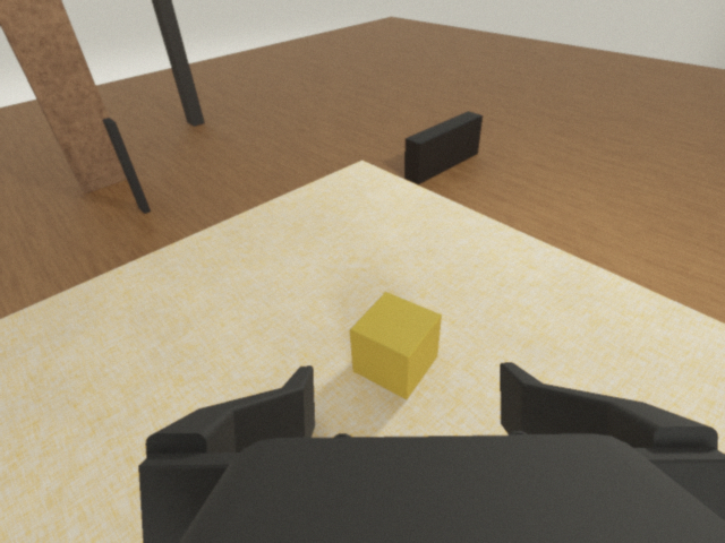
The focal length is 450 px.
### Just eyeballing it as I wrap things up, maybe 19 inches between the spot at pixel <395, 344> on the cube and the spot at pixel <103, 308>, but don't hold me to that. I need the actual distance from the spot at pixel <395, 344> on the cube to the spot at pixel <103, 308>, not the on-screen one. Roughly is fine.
13 inches.

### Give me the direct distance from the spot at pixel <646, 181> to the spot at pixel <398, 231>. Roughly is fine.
88 inches.

